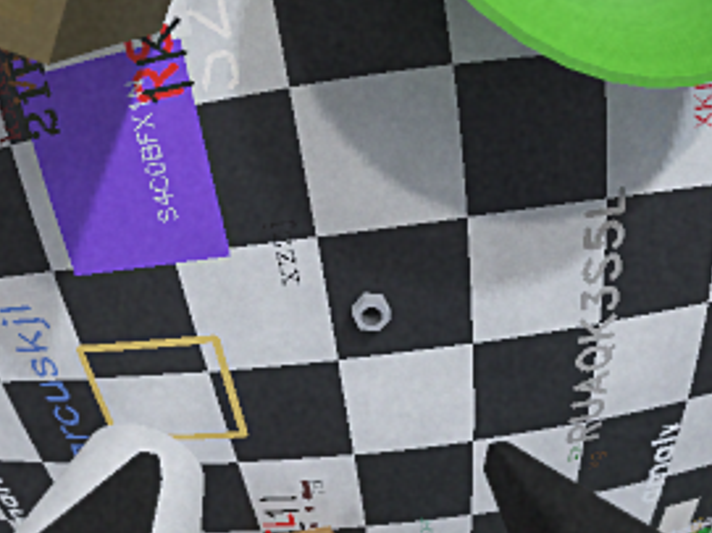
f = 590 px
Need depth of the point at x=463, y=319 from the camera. That's 23.4 cm.
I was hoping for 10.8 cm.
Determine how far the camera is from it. I'd say 23.4 cm.
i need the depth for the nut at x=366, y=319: It's 23 cm away.
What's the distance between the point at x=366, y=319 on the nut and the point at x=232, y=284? Looks like 5.4 cm.
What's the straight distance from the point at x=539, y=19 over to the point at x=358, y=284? Approximately 11.9 cm.
